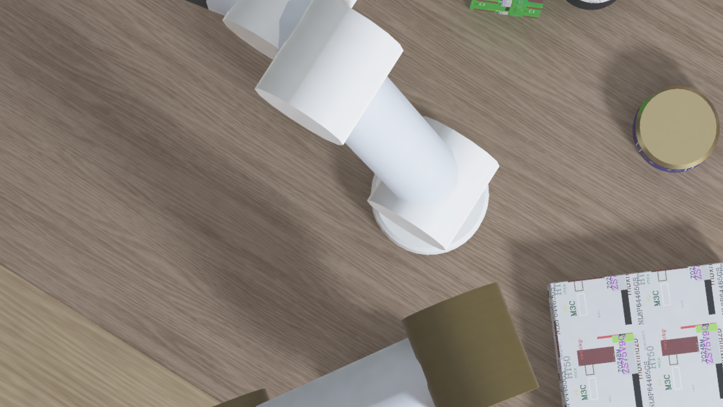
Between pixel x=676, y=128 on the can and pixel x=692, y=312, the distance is 0.2 m.
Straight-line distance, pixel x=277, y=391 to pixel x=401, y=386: 0.6 m.
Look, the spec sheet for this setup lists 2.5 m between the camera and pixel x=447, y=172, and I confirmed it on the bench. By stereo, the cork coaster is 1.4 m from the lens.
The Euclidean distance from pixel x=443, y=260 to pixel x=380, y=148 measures 0.3 m.
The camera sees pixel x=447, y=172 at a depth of 2.5 m.
